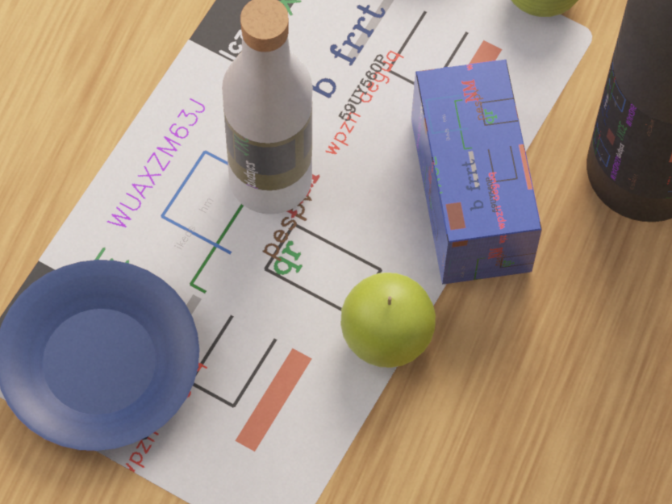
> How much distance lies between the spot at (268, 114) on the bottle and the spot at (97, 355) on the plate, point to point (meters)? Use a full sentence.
The straight-line distance between the spot at (268, 114) on the bottle and the spot at (97, 355) on the plate is 0.22 m.
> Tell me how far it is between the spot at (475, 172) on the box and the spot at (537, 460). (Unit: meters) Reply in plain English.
Straight-line distance, the spot at (475, 172) on the box to the spot at (537, 460): 0.2 m.
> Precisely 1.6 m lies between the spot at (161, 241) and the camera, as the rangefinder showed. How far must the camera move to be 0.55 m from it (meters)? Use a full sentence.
It works out to 1.05 m.
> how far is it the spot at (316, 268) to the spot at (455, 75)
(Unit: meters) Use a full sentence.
Taking depth into account, the spot at (316, 268) and the spot at (455, 75) are 0.17 m apart.
